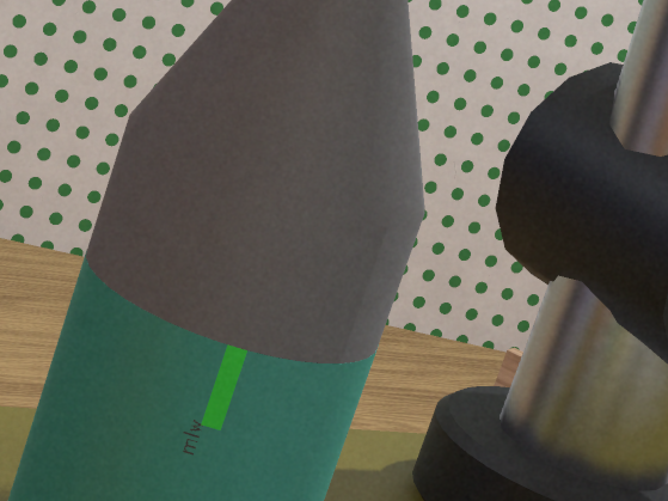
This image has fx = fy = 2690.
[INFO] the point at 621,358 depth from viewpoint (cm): 98
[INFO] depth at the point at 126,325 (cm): 64
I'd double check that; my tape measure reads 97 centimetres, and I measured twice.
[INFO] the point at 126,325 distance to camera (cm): 97
